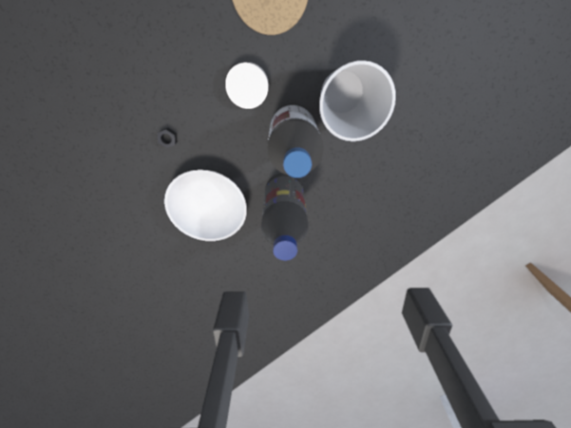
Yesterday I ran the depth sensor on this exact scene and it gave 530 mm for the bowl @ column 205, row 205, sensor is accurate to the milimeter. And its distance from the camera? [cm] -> 53
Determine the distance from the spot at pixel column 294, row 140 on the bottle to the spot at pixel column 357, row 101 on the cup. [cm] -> 17.6
